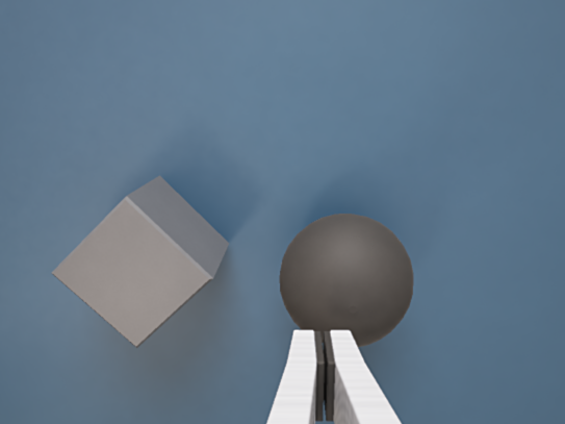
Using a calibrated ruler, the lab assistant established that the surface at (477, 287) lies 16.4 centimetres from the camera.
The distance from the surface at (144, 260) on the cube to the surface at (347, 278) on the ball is 5.6 centimetres.
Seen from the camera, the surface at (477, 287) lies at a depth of 16.4 centimetres.
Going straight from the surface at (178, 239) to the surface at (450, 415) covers 12.6 centimetres.
